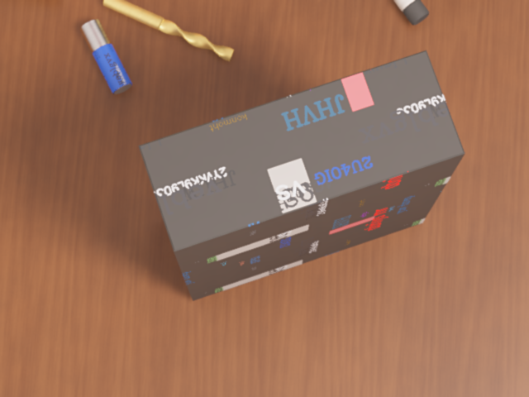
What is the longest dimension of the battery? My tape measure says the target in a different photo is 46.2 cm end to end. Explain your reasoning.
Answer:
Depth ≈ 100.5 cm
Edge pixels: (88, 22), (123, 91)
Span in the image = √((123 − 88)² + (91 − 22)²) = 77 px
Focal length ≈ 1520 px
True span = depth × span in the image / focal length = 100.5 × 77 / 1520 = 5.1 cm
